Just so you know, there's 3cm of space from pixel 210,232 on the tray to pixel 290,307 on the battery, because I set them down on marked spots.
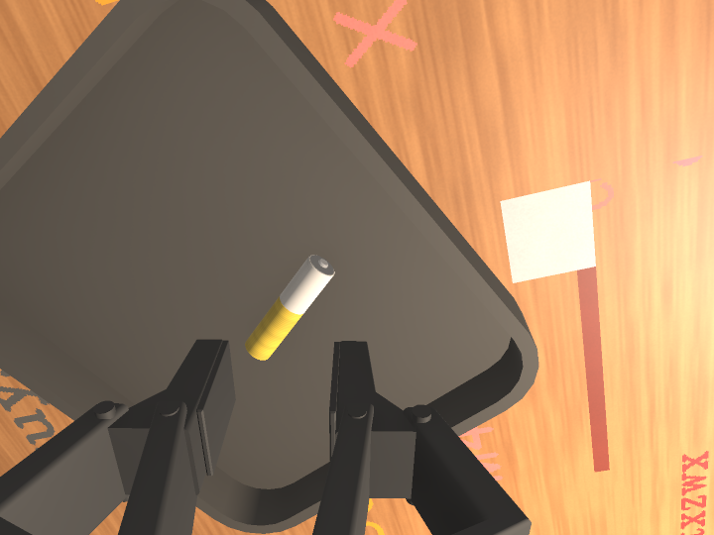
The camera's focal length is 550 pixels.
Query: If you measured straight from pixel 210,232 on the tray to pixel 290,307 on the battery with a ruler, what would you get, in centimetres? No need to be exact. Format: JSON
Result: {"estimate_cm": 3}
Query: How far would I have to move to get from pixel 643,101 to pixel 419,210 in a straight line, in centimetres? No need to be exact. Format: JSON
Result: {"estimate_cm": 6}
